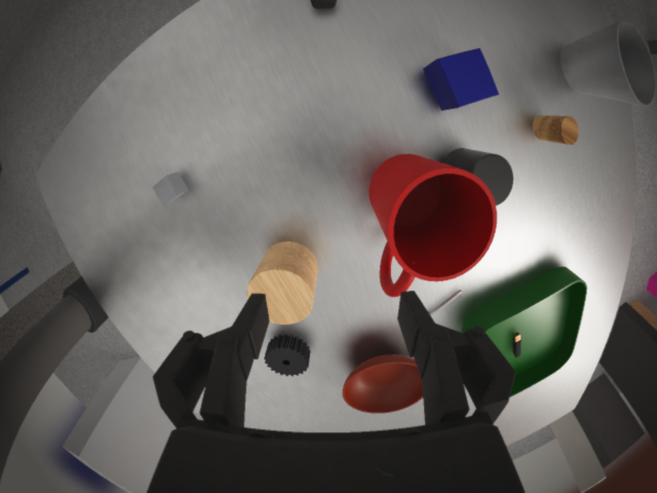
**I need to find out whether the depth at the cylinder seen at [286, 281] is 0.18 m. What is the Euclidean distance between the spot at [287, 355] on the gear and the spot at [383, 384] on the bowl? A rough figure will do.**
0.15 m.

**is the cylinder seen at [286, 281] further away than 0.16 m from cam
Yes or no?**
Yes.

